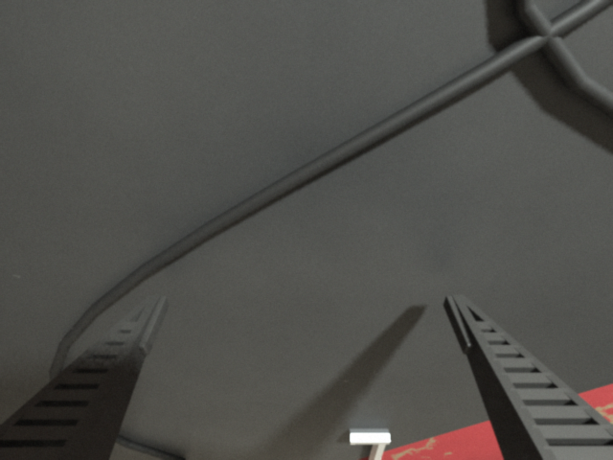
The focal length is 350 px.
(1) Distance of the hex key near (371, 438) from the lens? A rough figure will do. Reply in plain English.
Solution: I'd estimate 18 centimetres.
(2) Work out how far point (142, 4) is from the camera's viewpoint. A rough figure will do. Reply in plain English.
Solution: About 7 centimetres from the camera.
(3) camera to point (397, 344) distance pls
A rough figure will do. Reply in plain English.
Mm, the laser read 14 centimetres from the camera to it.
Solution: The answer is 14 centimetres.
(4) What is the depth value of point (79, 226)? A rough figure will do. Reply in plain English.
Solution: The depth is 10 centimetres.
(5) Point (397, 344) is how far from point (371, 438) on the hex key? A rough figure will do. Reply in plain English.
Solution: Straight line: 8 centimetres.
